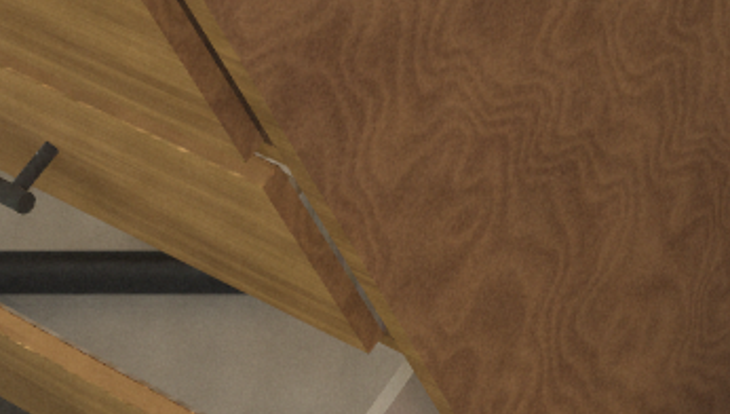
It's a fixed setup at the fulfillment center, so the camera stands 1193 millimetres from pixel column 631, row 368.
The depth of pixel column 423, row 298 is 1010 millimetres.
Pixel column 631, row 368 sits 1193 millimetres from the camera.
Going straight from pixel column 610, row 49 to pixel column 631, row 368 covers 208 millimetres.
